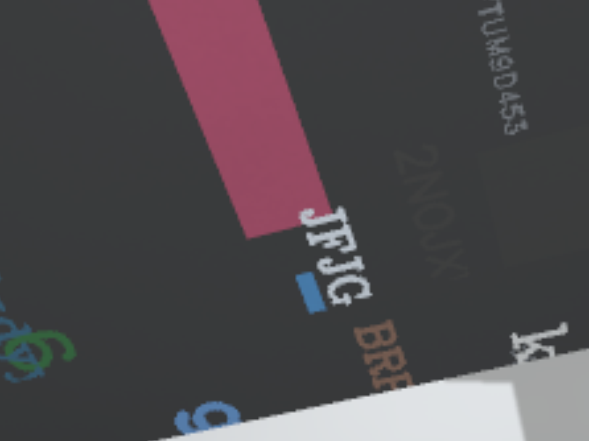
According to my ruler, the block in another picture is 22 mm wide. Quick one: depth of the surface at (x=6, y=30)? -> 80 mm
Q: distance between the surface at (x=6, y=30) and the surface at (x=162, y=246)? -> 24 mm
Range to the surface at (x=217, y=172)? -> 88 mm
